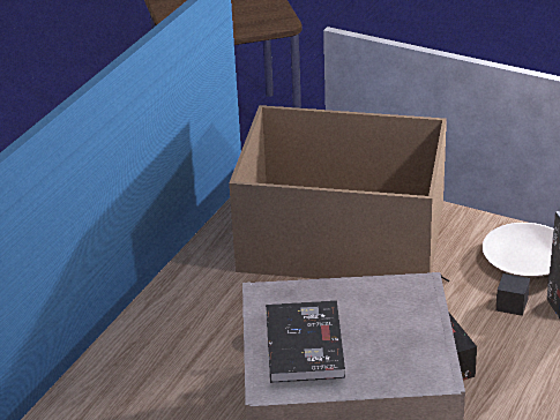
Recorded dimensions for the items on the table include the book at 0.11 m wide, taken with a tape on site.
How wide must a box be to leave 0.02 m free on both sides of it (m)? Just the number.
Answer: 0.15
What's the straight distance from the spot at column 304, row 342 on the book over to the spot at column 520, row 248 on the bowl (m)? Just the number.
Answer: 0.76
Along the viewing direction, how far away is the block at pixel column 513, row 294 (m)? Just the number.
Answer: 2.55
